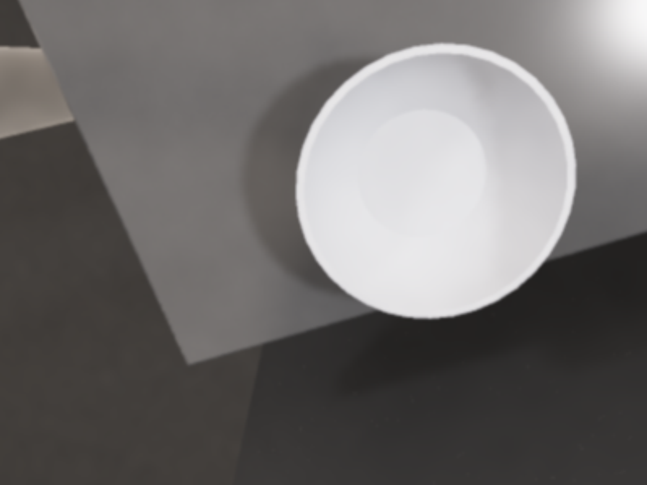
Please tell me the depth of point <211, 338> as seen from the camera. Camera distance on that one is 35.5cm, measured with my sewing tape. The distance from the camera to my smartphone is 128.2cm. 35.5cm
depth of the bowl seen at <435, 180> about 31.6cm
